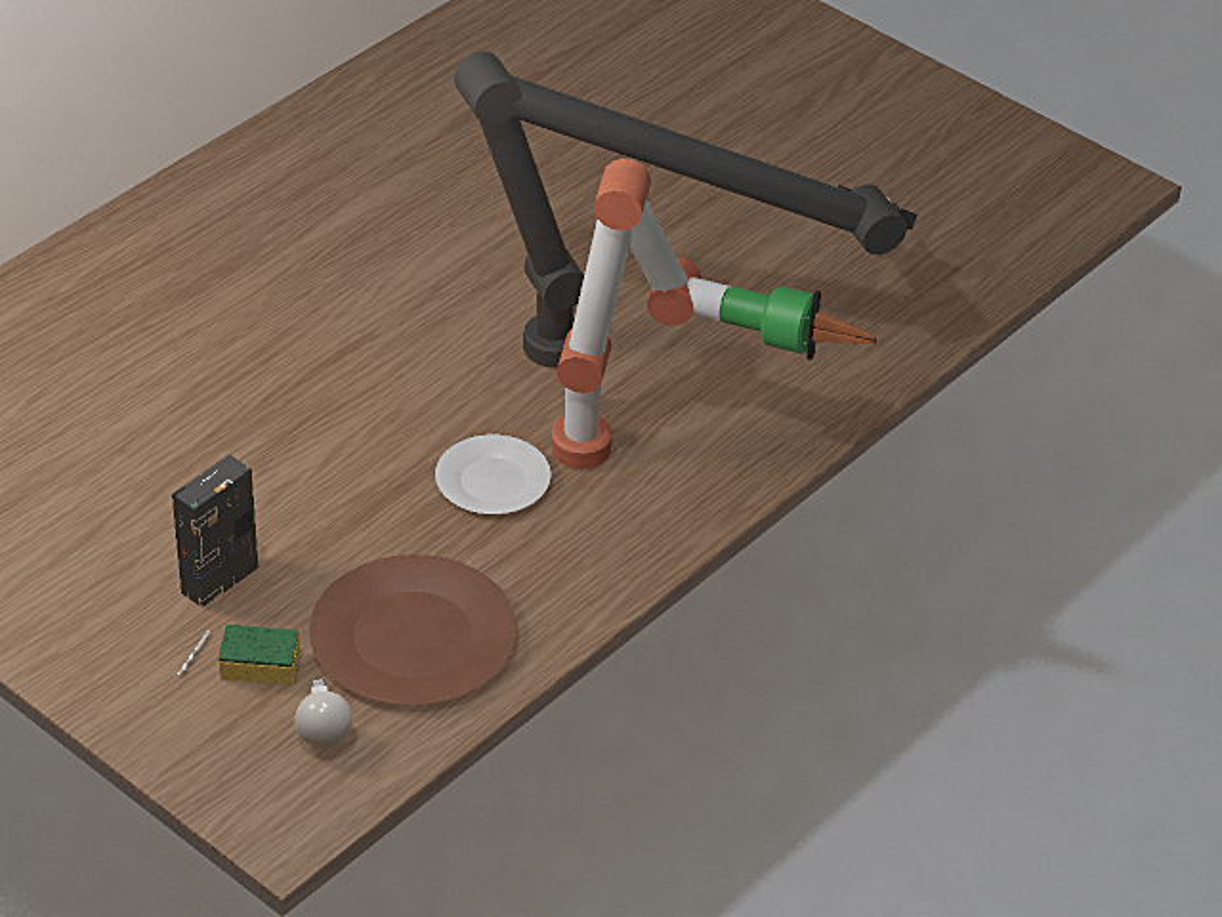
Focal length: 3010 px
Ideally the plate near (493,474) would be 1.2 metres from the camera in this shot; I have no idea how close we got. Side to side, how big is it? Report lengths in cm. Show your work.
Depth ≈ 382.8 cm
Edge pixels: (436, 474), (548, 474)
Apparent size = 548 - 436 = 112 px
Physical size = depth * apparent size / focal length = 382.8 * 112 / 3010 = 14.2 cm
